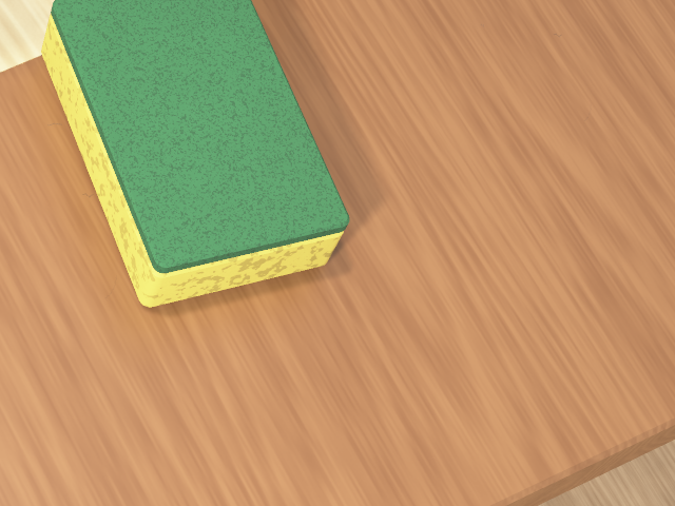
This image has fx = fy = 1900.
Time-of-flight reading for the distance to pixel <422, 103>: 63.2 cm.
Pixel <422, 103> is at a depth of 63.2 cm.
